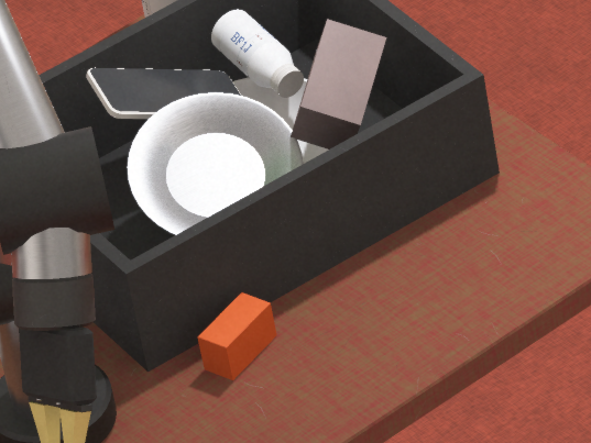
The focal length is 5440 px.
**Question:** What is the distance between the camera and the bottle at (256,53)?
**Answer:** Estimated at 5.14 m.

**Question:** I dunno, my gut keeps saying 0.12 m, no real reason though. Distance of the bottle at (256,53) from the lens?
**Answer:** Estimated at 5.14 m.

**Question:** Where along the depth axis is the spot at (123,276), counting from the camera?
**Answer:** I'd estimate 4.9 m.

